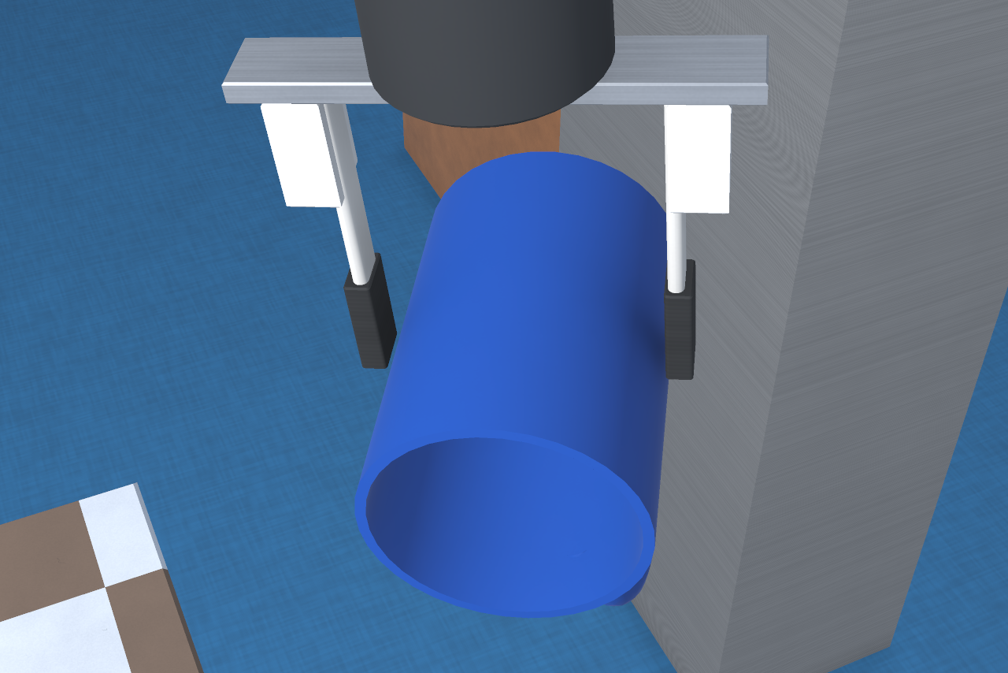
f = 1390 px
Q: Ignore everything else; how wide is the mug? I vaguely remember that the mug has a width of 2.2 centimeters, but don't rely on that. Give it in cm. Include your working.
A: Distance ≈ 37.4 cm
Edge pixels: (397, 347), (665, 421)
Size in pixels = √((665 − 397)² + (421 − 347)²) = 278 px
Actual size = distance × size in pixels / focal length = 37.4 × 278 / 1390 = 7.5 cm
